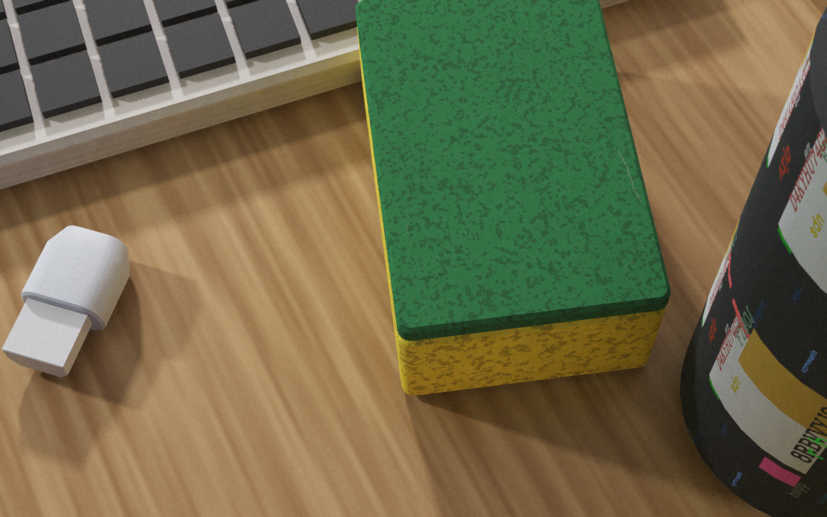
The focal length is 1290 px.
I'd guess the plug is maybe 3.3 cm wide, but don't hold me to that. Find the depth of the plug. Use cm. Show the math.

Actual size: about 2.3 cm
Endpoints: (26, 282), (108, 320)
Size in the image = sqrt((108 - 26)^2 + (320 - 282)^2) = 90 px
Distance = focal length * actual size / size in the image = 1290 * 2.3 / 90 = 33.0 cm
